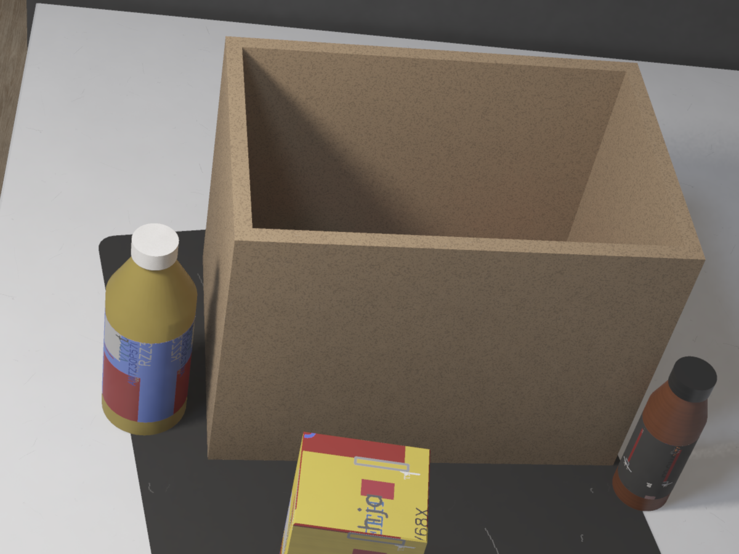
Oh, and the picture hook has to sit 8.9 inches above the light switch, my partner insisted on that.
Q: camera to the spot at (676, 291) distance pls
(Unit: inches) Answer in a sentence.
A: The spot at (676, 291) has a depth from the camera of 37.8 inches.
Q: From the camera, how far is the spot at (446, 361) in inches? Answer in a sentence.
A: Measured from the camera, the spot at (446, 361) is 39 inches away.
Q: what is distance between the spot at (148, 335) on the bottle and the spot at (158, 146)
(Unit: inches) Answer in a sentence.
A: The Euclidean distance from the spot at (148, 335) on the bottle to the spot at (158, 146) measures 13 inches.
